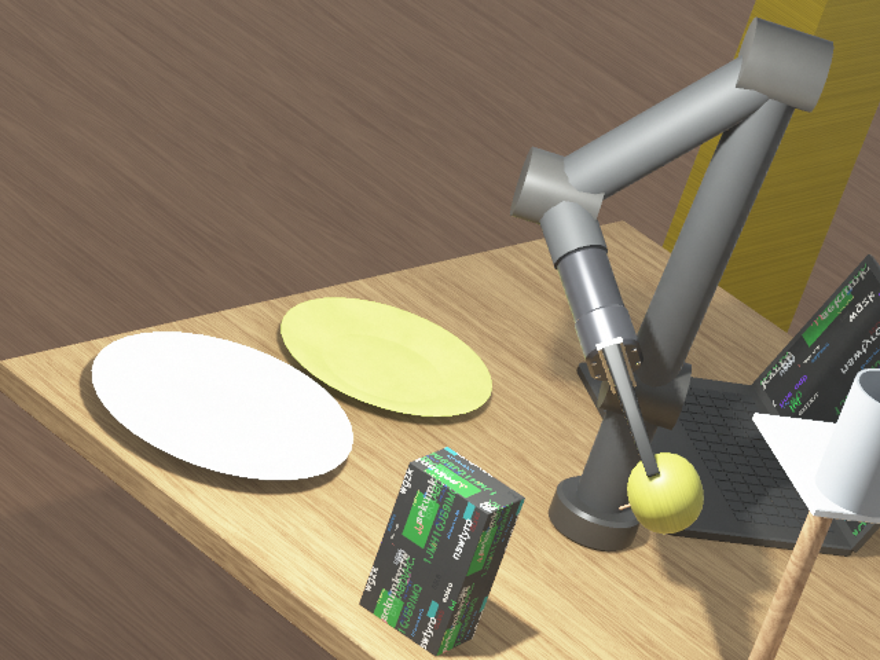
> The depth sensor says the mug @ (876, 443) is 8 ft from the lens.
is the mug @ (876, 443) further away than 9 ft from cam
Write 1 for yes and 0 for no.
0
